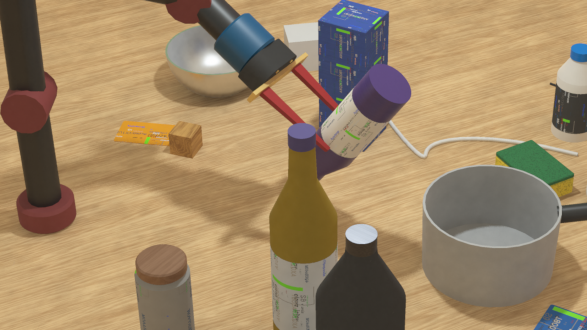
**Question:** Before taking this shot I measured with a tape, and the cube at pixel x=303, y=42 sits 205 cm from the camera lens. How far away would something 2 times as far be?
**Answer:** 410 cm

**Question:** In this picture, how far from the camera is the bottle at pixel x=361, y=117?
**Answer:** 160 cm

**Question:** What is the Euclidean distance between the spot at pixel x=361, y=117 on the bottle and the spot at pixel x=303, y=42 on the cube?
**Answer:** 47 cm

